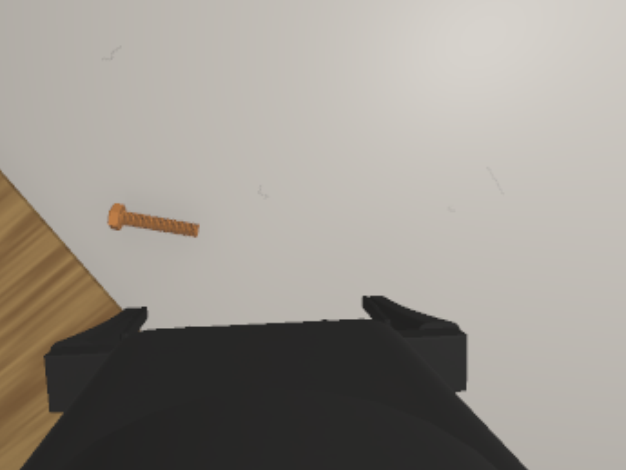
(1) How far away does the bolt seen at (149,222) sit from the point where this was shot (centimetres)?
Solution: 15.1
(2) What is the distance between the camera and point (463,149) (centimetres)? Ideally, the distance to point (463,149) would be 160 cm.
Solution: 17.1
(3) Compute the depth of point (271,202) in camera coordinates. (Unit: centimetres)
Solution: 16.3
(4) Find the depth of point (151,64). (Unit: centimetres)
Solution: 14.6
